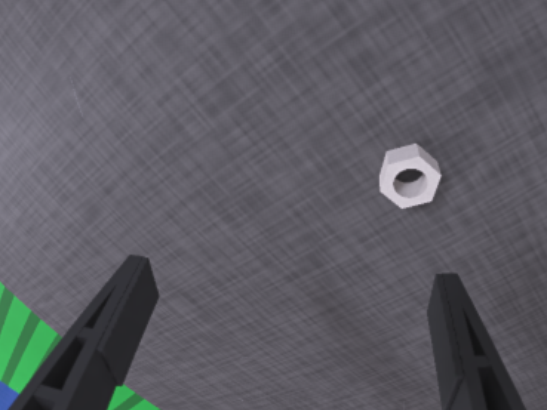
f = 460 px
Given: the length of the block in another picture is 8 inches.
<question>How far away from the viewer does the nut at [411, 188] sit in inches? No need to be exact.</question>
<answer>5 inches</answer>
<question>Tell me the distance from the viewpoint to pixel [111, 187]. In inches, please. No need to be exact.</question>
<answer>6 inches</answer>
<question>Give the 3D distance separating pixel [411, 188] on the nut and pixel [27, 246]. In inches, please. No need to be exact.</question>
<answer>7 inches</answer>
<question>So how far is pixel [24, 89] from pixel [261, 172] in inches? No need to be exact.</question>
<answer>4 inches</answer>
